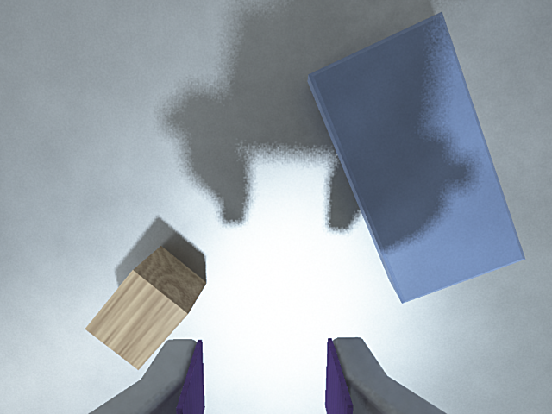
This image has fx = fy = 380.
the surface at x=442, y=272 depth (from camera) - 145 mm.
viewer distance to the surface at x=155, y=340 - 154 mm.
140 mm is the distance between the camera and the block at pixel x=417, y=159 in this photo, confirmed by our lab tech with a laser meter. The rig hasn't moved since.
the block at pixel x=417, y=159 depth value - 140 mm.
